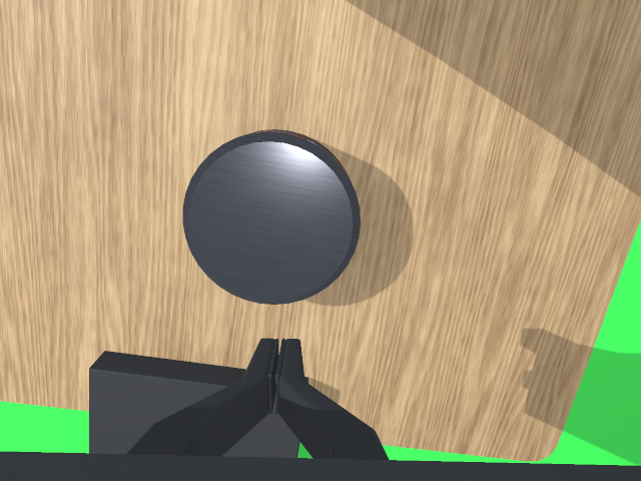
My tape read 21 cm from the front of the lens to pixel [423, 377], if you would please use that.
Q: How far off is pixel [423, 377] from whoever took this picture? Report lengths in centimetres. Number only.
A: 21
